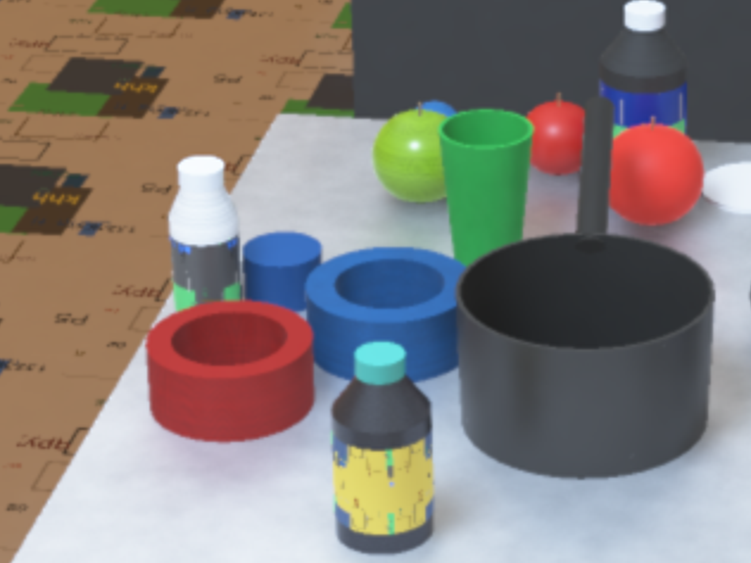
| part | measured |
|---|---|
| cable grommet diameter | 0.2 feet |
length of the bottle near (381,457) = 0.4 feet
